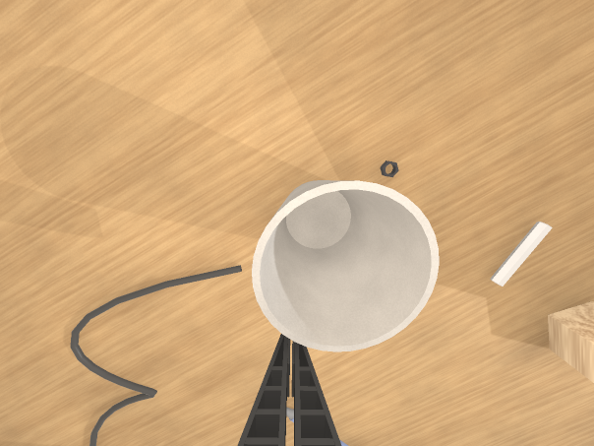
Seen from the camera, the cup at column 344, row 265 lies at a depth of 0.159 metres.
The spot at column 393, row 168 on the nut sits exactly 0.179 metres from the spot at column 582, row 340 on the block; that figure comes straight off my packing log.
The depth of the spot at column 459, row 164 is 0.168 metres.
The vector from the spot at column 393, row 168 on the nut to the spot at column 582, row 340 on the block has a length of 0.179 metres.
